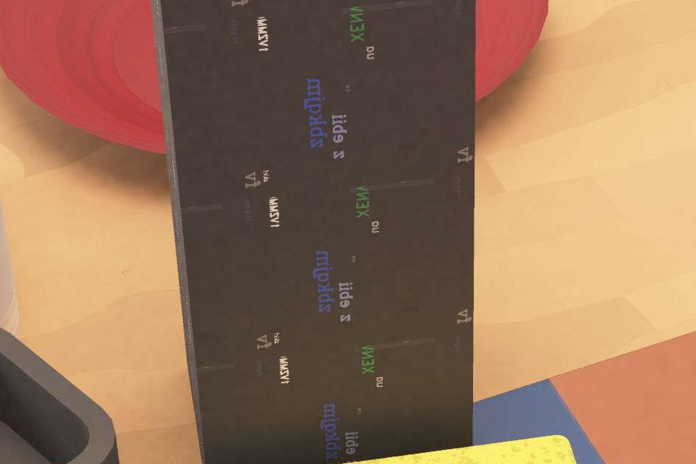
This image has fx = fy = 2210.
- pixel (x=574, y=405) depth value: 1.906 m
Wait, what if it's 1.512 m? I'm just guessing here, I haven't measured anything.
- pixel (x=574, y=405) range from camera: 1.906 m
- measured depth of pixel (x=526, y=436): 0.648 m
